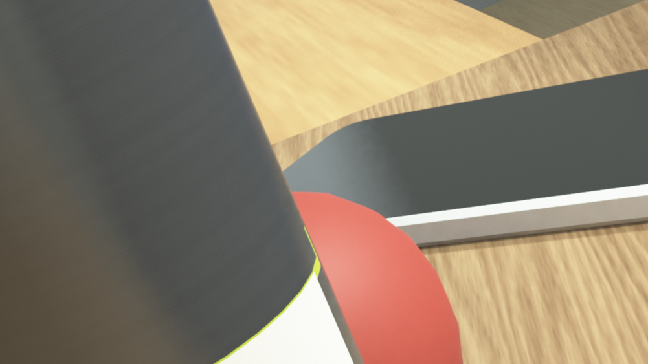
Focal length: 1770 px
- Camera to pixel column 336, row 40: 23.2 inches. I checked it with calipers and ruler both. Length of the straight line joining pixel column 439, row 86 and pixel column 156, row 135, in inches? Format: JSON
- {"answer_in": 12.8}
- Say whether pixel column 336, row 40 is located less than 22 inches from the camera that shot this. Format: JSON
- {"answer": false}
